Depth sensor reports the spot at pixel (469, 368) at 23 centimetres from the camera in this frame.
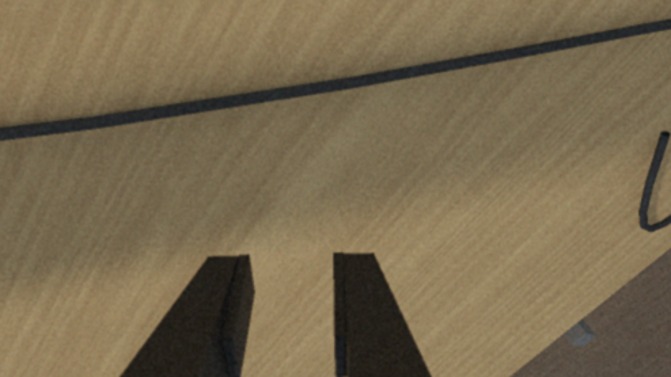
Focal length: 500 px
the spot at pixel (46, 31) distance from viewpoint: 8.8 centimetres
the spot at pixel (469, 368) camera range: 23 centimetres
